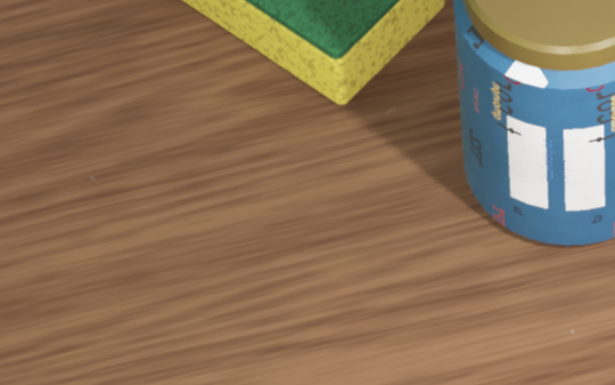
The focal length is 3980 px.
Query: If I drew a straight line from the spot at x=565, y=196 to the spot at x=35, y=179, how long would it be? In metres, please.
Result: ~0.23 m
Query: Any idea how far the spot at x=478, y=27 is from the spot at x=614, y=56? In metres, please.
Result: ~0.05 m
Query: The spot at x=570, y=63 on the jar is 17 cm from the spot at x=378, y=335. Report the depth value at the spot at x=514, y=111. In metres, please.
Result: ~1.67 m
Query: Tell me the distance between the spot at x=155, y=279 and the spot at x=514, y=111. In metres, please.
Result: ~0.19 m
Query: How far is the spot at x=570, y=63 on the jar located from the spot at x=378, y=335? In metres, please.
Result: 0.17 m
